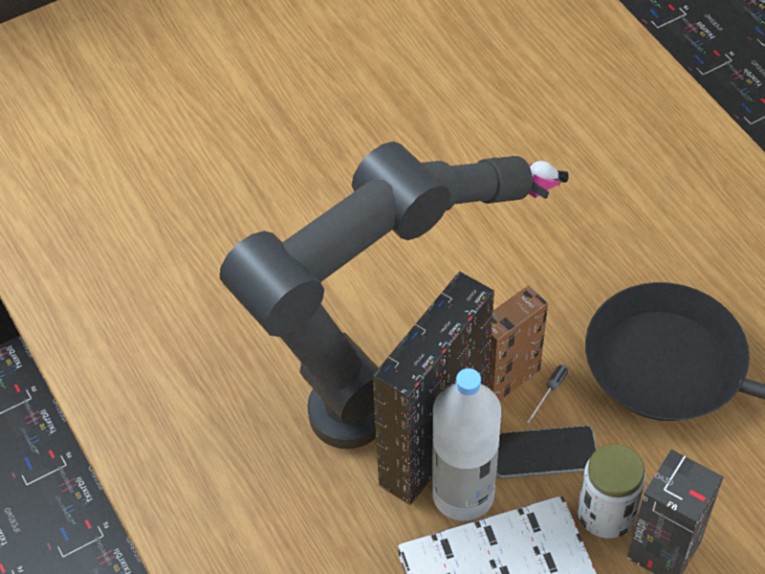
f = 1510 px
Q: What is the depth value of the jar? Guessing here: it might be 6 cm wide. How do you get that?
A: Actual size ≈ 7.8 cm
Edges: (582, 483), (640, 498)
Size in pixels = sqrt((640 - 582)^2 + (498 - 483)^2) = 60 px
Depth = focal length * actual size / size in pixels = 1510 * 7.8 / 60 = 196.3 cm
